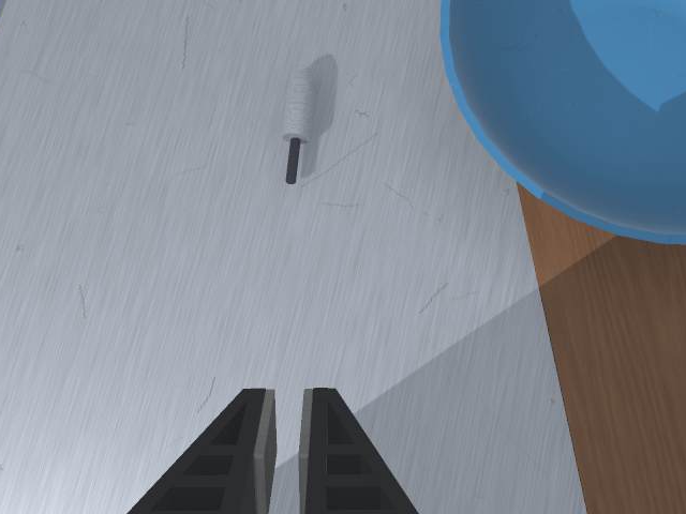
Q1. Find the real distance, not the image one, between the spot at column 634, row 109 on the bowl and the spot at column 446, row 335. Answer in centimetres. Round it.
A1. 11 cm

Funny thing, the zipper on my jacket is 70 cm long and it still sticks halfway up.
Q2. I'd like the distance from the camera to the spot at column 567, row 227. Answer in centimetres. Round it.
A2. 25 cm

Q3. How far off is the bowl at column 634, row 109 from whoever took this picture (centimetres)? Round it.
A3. 26 cm

